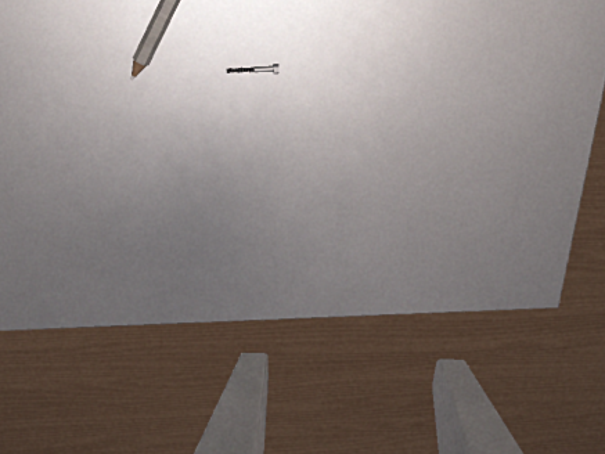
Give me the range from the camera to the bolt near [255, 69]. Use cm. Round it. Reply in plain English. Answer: About 35 cm.
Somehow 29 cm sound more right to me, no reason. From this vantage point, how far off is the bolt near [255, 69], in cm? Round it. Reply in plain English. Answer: Depth: 35 cm.
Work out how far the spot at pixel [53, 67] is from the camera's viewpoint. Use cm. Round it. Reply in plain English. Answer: 34 cm from the camera.
